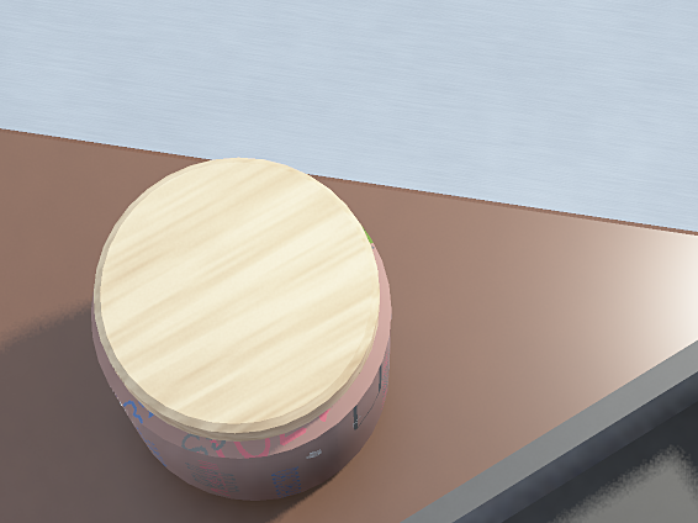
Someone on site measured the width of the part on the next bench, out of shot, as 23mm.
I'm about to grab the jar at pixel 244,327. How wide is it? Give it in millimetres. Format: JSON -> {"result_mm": 78}
